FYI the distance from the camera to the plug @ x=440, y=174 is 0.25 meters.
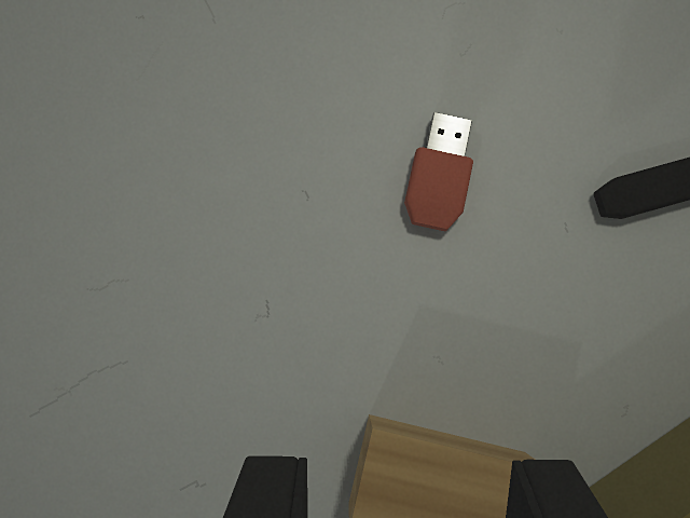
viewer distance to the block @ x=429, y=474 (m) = 0.213
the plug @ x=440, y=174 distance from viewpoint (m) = 0.25
